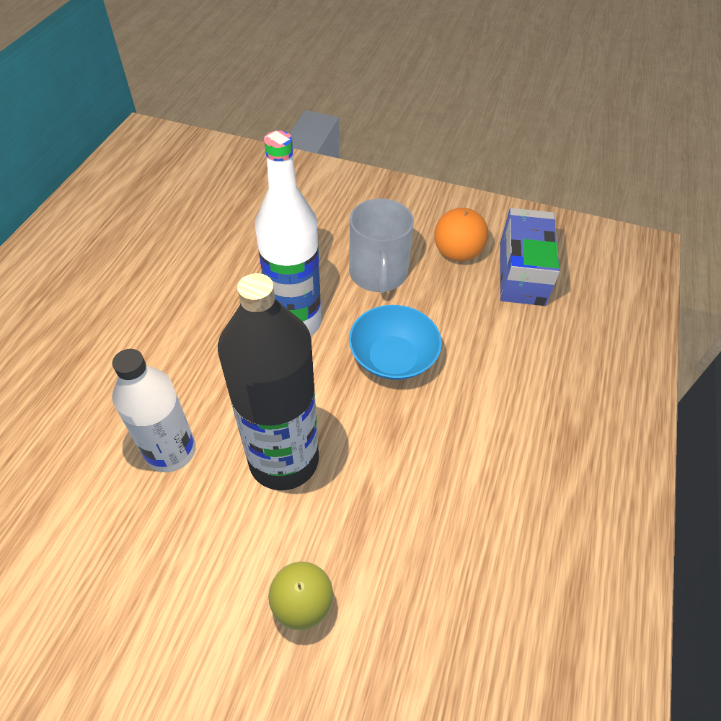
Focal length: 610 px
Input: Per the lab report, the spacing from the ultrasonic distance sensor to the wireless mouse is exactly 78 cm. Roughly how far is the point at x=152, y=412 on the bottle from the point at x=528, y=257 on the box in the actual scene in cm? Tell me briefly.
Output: Around 55.7 cm.
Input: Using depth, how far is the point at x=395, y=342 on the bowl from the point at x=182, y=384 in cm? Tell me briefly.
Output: That's roughly 30 cm.
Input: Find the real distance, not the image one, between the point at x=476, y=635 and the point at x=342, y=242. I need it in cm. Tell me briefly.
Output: I'd say 61.5 cm.
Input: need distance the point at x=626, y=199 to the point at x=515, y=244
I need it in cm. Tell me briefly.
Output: My estimate is 167 cm.
